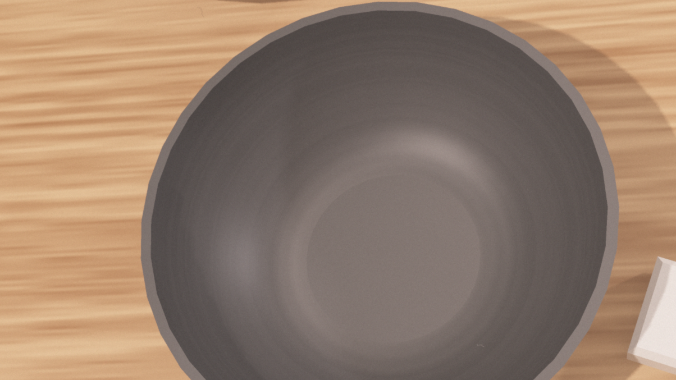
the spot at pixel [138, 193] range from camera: 16 inches.
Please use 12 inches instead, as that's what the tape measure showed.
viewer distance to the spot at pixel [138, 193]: 12 inches.
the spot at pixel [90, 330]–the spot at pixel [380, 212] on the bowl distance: 3 inches.
